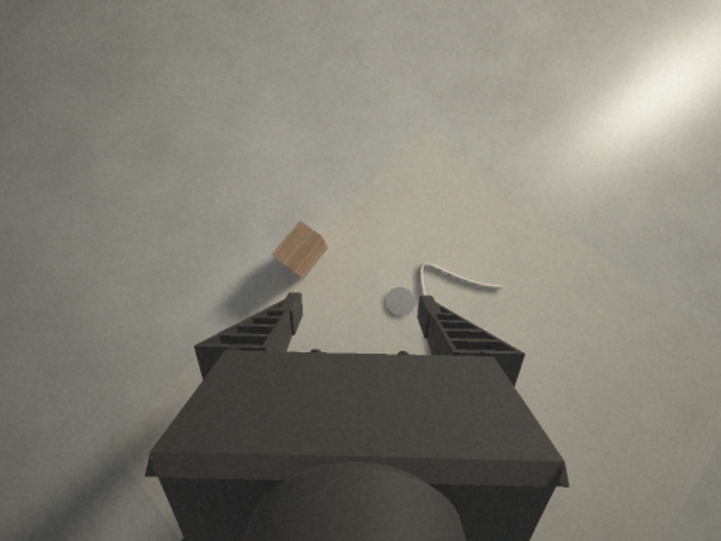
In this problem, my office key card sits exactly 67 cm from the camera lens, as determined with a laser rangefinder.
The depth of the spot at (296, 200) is 25 cm.
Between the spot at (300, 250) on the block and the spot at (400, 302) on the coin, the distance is 9 cm.
